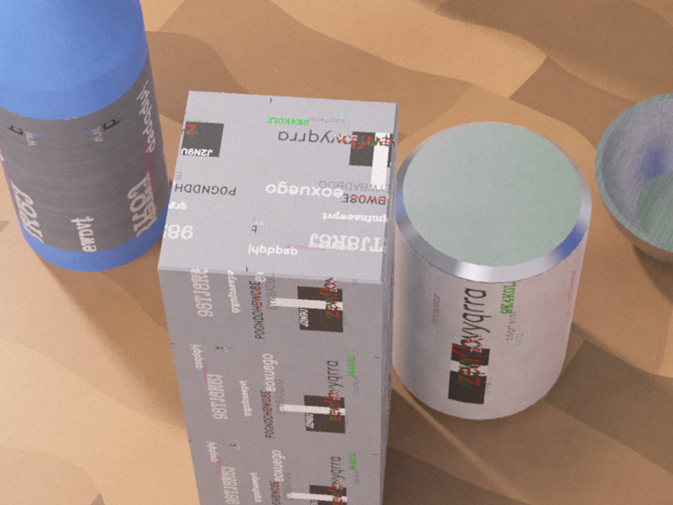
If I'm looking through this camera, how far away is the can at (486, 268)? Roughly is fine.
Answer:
about 61 cm
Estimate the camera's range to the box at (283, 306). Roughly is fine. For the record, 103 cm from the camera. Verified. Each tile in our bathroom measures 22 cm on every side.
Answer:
103 cm
